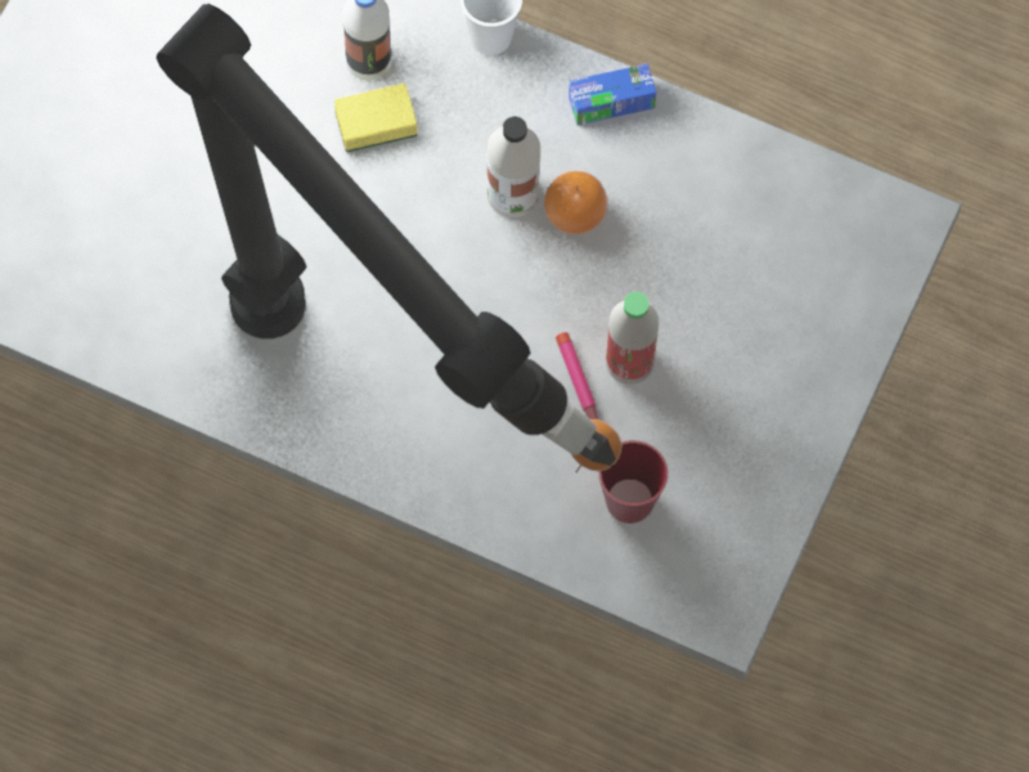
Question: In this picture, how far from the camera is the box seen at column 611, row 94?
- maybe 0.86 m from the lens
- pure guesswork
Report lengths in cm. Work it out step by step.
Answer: Real size ~ 5.5 cm
Edge pixels: (607, 73), (617, 116)
Apparent size = sqrt((617 - 607)**2 + (116 - 73)**2) = 44 px
Focal length ~ 3660 px
Distance = focal length * real size / apparent size = 3660 * 5.5 / 44 = 457.5 cm
